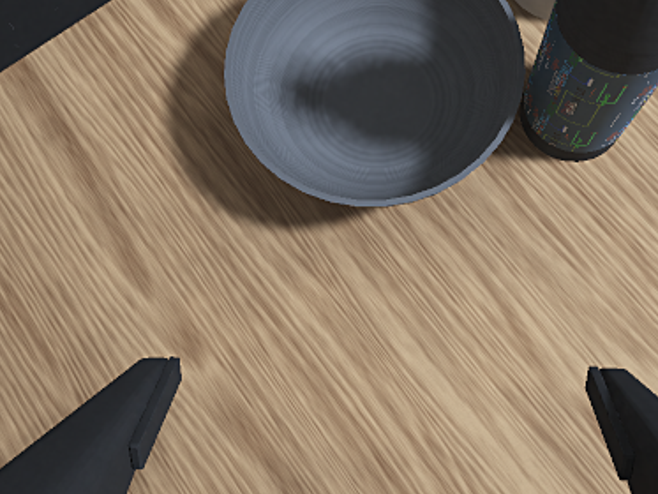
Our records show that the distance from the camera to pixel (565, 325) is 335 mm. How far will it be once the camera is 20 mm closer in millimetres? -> 315 mm
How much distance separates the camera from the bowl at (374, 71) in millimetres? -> 371 mm
